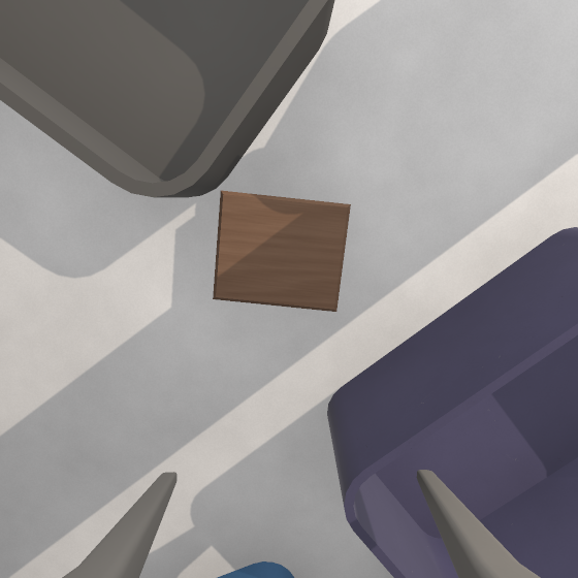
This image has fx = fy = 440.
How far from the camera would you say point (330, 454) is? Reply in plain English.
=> Estimated at 222 mm.
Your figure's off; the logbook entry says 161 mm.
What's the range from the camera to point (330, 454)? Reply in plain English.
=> It's 161 mm.
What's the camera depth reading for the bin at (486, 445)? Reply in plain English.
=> The depth is 158 mm.
